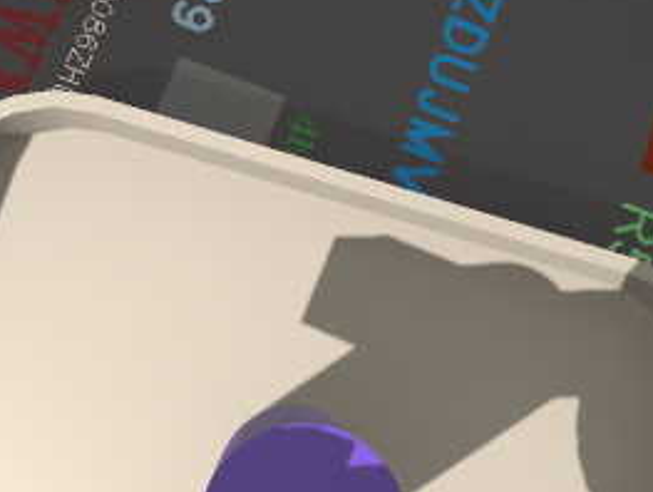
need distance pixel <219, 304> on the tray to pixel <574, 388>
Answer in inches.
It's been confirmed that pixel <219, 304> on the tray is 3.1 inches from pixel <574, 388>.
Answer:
3.1 inches
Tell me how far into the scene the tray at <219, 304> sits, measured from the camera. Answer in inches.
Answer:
7.7 inches
